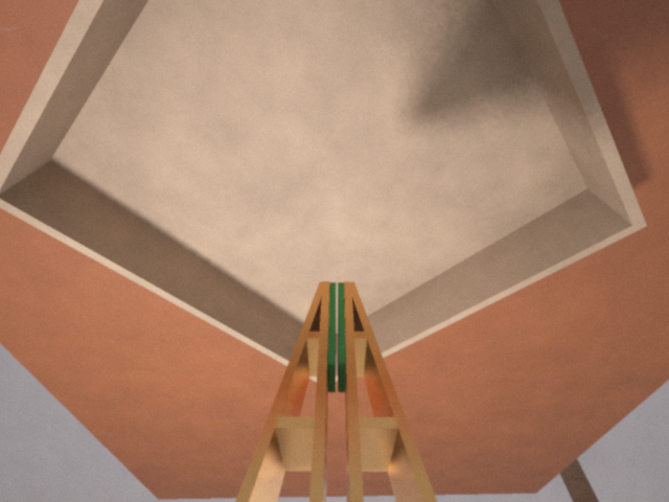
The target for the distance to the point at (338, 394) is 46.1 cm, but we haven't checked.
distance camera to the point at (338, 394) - 47 cm.
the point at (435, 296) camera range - 31.1 cm.
